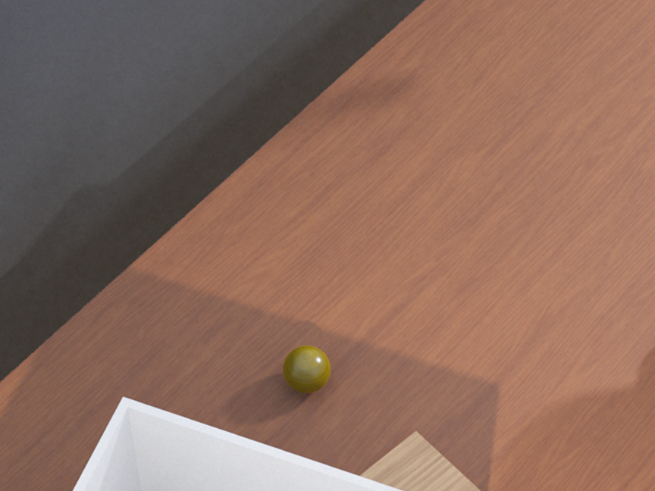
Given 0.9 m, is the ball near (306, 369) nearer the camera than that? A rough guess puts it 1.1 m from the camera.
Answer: No
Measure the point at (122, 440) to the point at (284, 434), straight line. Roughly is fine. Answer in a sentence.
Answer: It comes to 0.2 m.
